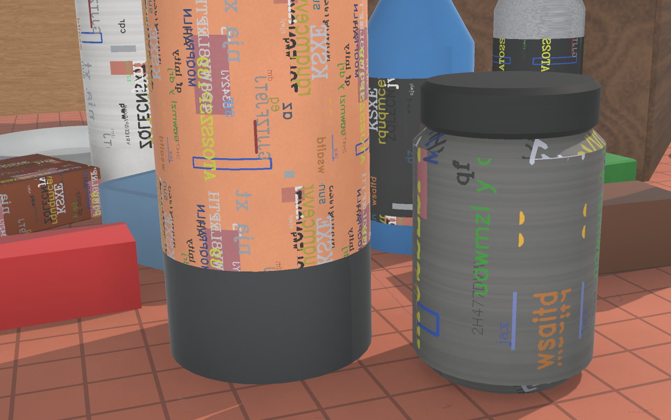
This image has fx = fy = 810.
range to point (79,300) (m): 0.331
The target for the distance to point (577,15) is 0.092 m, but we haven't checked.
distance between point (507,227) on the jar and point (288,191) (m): 0.069
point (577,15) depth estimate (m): 0.473
